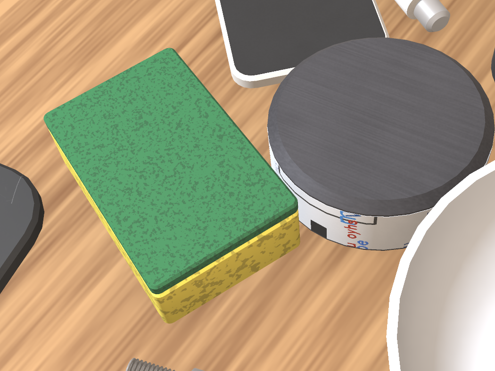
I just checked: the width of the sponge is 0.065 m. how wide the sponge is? 0.065 m
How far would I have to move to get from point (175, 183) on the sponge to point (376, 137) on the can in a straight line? 0.078 m
